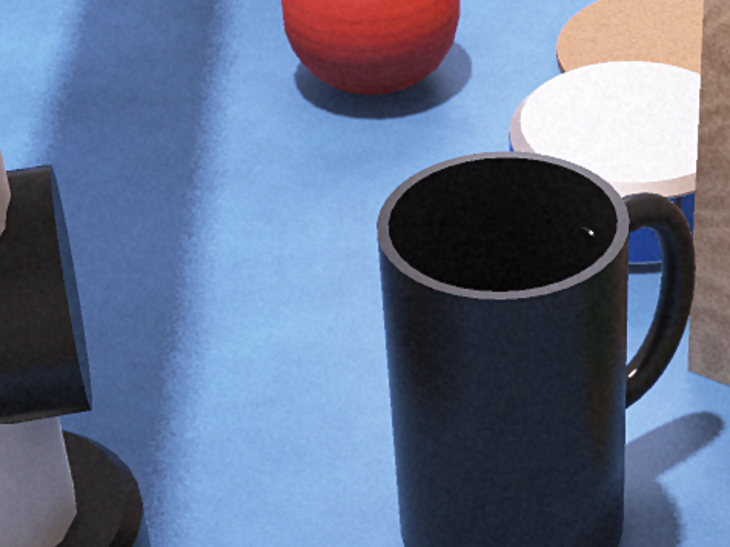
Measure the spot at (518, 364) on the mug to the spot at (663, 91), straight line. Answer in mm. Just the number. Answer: 221
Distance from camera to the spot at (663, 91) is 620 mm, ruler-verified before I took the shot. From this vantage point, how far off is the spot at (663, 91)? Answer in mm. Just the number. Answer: 620
